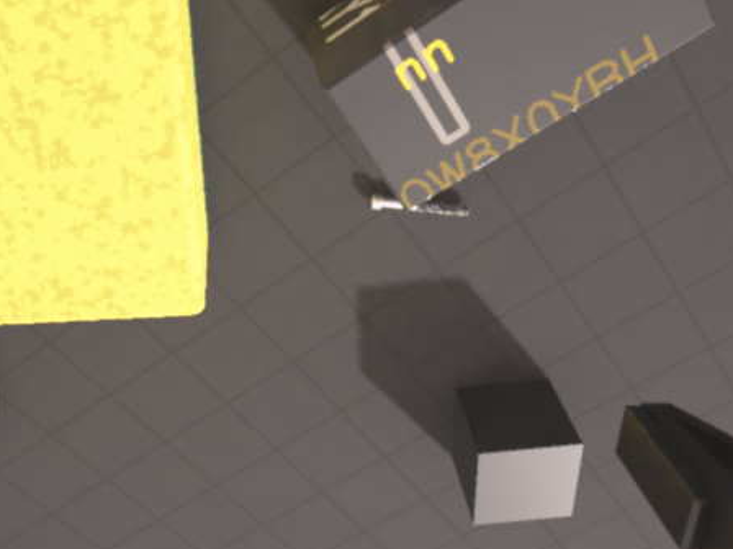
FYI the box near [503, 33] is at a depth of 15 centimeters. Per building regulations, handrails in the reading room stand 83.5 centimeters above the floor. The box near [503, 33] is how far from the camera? 15 centimeters.
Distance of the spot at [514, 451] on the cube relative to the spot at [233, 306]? 8.6 centimeters.
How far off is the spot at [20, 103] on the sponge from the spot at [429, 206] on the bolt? 10.4 centimeters.
